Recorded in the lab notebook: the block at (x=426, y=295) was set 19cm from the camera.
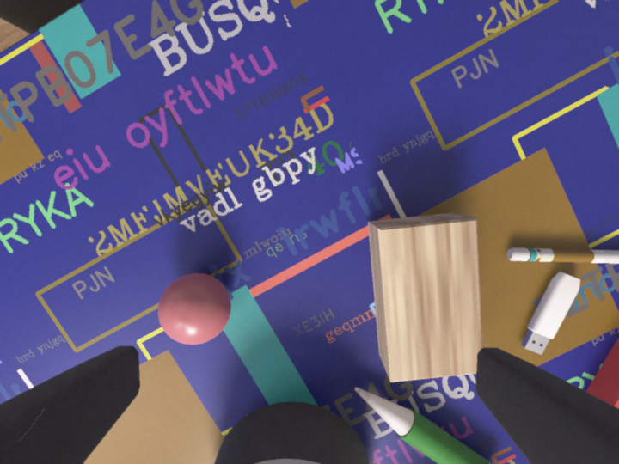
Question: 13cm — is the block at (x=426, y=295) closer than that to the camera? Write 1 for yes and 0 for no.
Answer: 0

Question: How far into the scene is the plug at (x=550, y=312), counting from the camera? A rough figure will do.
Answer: 22cm

